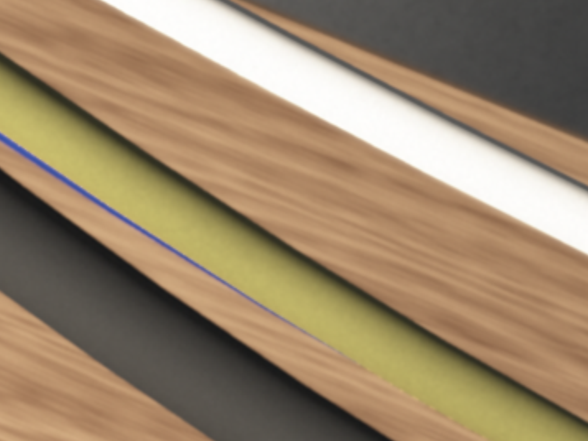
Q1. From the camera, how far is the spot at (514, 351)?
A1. 84cm

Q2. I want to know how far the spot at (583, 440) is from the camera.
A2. 59cm

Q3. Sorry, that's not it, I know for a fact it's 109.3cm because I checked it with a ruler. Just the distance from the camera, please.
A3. 109.3cm

